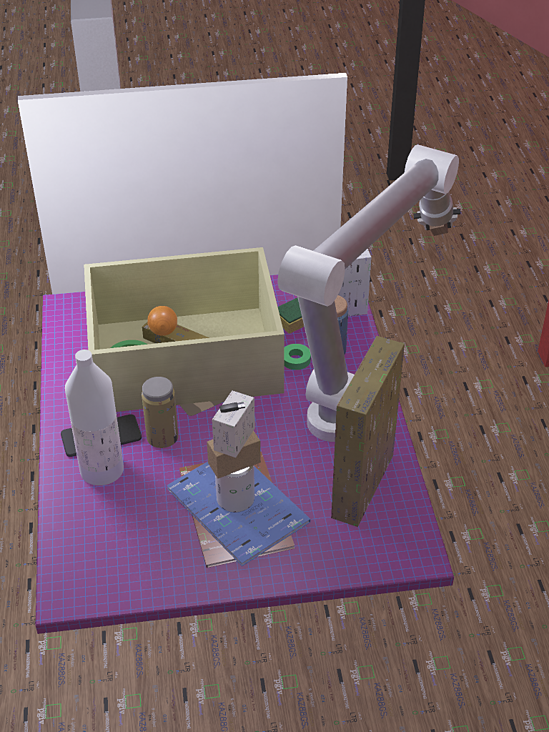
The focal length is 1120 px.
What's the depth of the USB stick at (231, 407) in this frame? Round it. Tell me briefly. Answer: About 2 m.
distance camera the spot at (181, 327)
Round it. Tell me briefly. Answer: Around 2.5 m.
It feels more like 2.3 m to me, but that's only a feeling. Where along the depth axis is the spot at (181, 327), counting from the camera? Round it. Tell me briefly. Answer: I'd estimate 2.5 m.
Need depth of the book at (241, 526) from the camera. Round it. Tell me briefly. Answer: It's 2.1 m away.
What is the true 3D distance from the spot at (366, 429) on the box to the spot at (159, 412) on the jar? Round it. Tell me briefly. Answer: Approximately 0.5 m.
